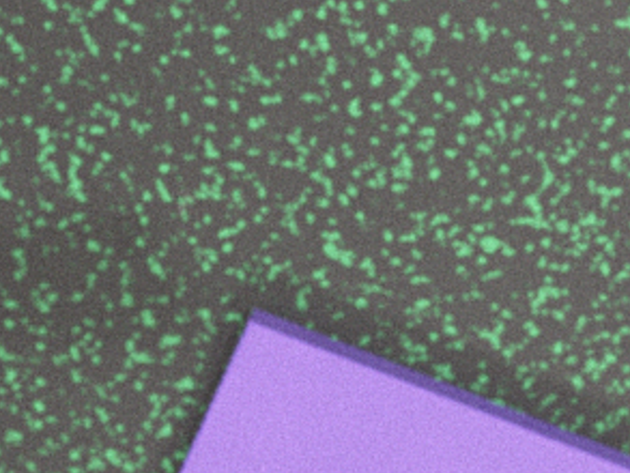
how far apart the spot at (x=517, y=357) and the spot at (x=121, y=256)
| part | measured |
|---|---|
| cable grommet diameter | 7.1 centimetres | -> 6.7 centimetres
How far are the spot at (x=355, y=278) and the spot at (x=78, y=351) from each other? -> 4.9 centimetres
